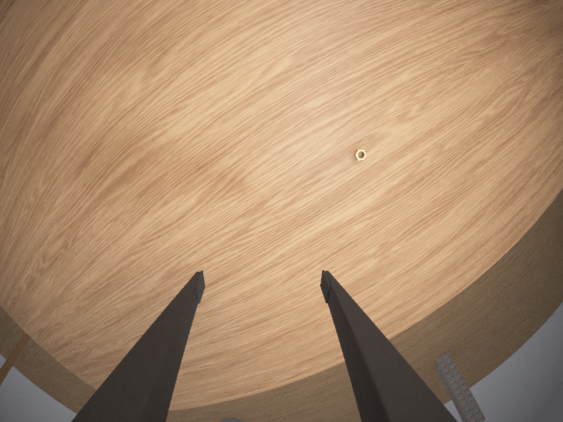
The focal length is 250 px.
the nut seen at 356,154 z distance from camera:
21.7cm
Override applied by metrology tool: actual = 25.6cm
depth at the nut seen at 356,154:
25.6cm
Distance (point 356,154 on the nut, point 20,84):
44.5cm
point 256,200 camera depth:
27.2cm
